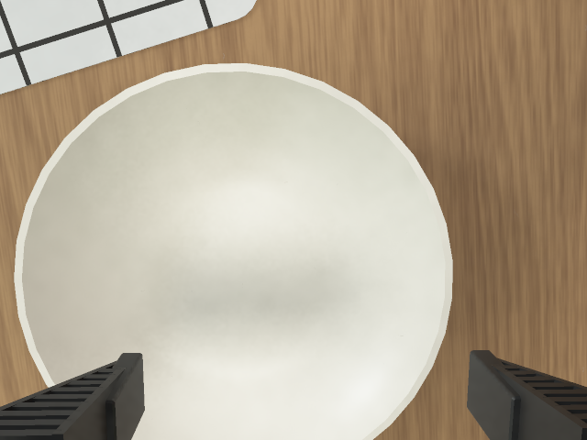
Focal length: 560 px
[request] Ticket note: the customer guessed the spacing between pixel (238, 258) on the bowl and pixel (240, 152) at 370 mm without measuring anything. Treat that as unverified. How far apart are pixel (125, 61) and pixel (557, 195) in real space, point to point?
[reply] 200 mm
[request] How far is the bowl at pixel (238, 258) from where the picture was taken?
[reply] 247 mm
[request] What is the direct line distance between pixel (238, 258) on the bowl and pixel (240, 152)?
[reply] 47 mm
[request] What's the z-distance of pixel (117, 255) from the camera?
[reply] 242 mm
